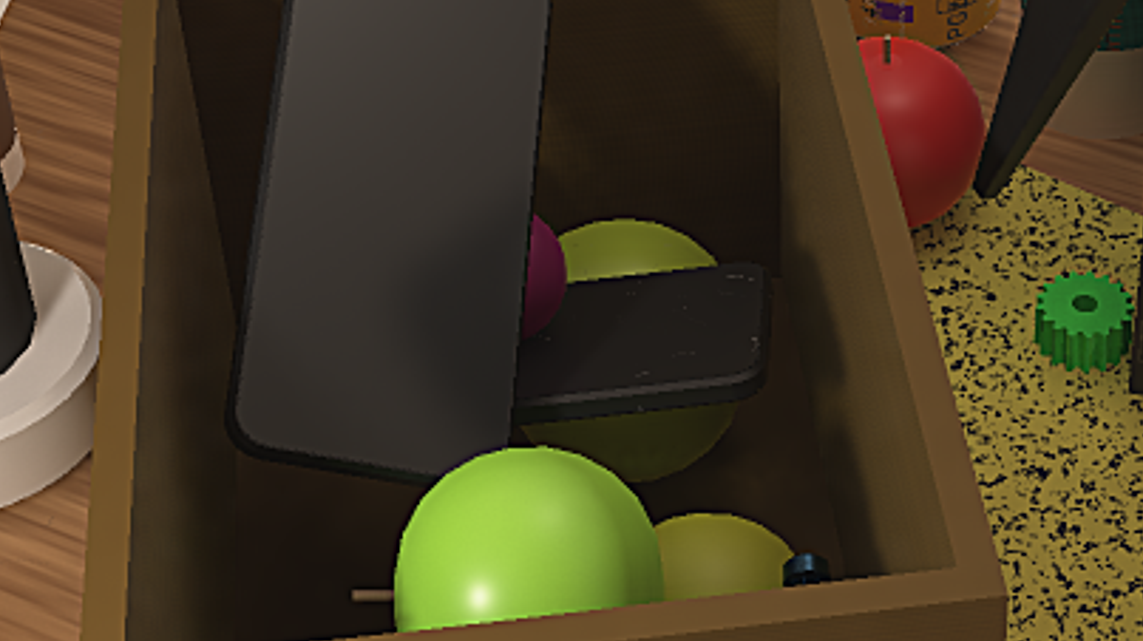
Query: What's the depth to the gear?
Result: 894 mm or so.
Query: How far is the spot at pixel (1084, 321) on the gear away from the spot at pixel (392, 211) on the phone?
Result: About 258 mm, straight-line.
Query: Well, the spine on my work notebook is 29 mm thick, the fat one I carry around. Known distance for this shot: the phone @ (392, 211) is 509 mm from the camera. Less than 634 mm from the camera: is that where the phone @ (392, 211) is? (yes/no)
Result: yes
